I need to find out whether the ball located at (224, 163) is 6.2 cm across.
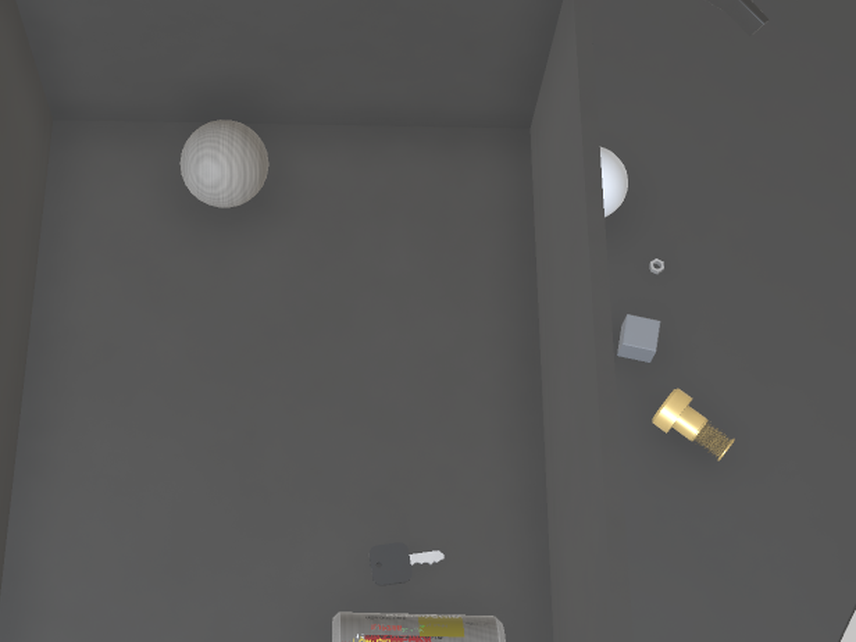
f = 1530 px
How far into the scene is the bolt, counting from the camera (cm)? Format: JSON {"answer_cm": 107.6}
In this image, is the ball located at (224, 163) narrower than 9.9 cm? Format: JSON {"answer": true}
